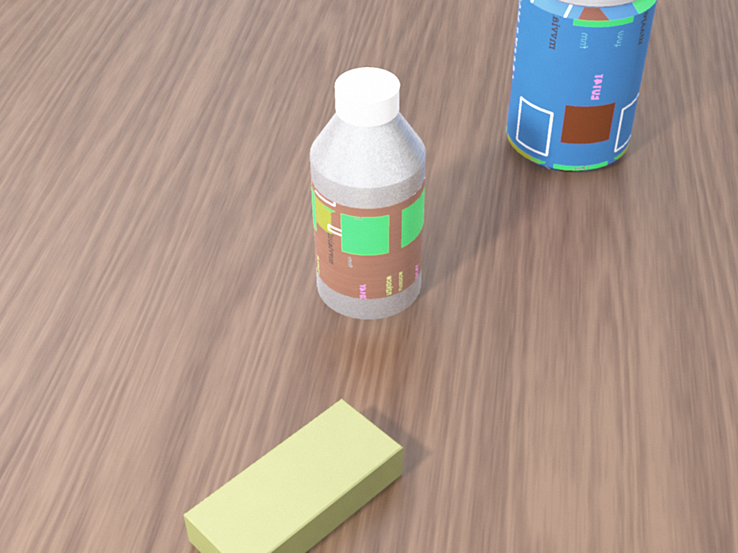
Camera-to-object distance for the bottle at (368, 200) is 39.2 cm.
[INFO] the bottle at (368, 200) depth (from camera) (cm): 39.2
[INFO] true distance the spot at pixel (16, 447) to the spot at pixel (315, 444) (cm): 11.2
